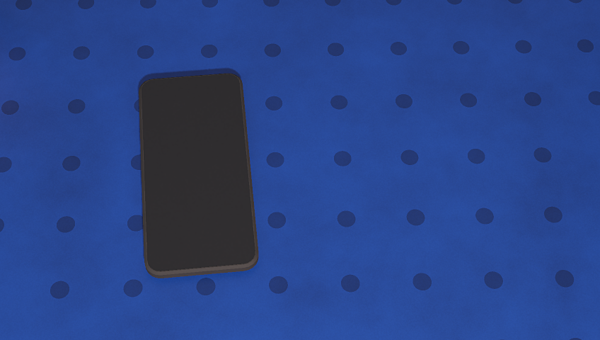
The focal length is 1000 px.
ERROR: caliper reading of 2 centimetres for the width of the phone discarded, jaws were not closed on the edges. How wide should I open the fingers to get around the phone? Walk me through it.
Depth ≈ 64.5 cm
Edge pixels: (142, 179), (250, 170)
Size in the image = sqrt((250 - 142)^2 + (179 - 170)^2) = 108 px
Actual size = depth * size in the image / focal length = 64.5 * 108 / 1000 = 7.0 cm
